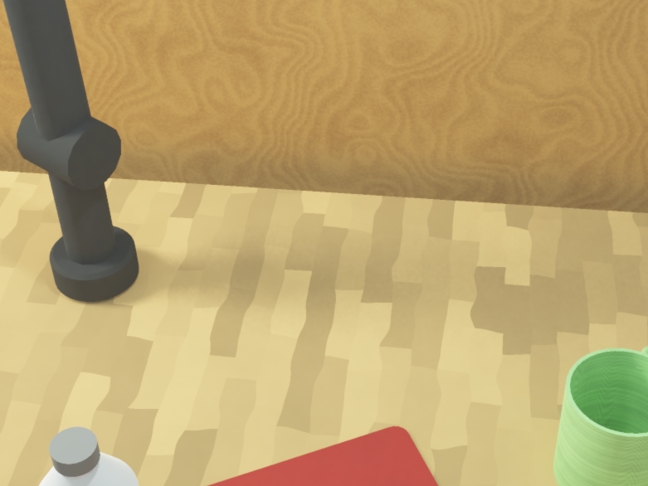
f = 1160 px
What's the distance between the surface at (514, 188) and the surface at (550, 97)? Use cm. 11.9 centimetres
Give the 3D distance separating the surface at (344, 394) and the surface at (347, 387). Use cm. 0.8 centimetres
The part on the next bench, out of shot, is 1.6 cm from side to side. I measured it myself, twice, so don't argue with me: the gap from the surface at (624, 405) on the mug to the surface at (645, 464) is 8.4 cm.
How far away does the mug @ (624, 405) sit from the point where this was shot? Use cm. 91.9 centimetres
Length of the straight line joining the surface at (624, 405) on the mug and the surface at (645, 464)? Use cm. 8.4 centimetres
